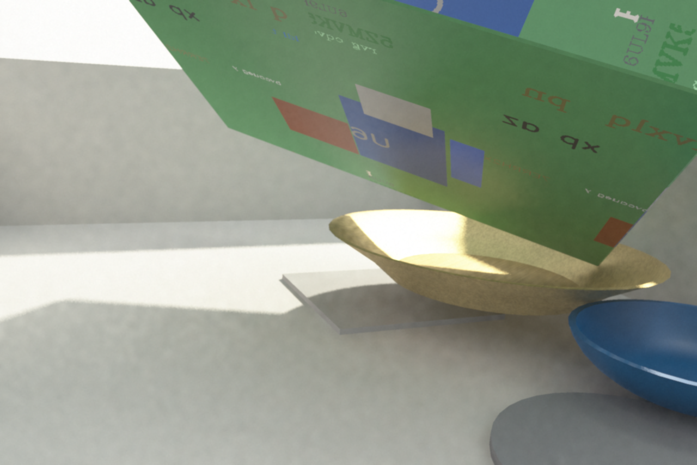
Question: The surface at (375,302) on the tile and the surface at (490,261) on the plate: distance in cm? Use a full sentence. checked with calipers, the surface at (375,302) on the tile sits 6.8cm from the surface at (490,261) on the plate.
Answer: The segment joining the surface at (375,302) on the tile and the surface at (490,261) on the plate has a length of 6.8cm.

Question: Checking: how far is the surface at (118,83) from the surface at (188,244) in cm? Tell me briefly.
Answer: Straight-line distance, the surface at (118,83) to the surface at (188,244): 12.1cm.

